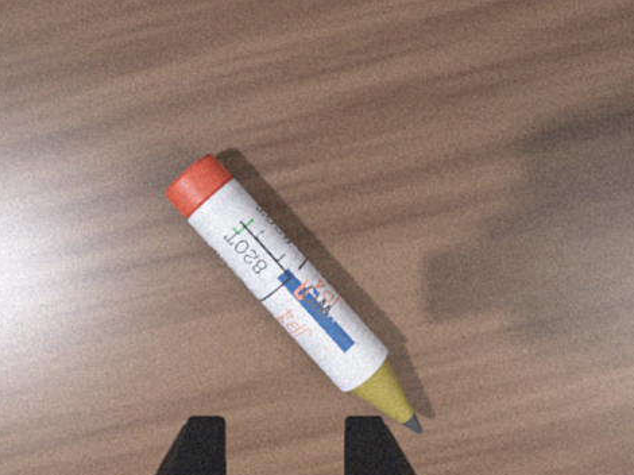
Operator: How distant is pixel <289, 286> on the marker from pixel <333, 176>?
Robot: about 38 mm
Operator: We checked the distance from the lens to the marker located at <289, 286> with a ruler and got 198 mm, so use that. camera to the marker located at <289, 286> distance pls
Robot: 198 mm
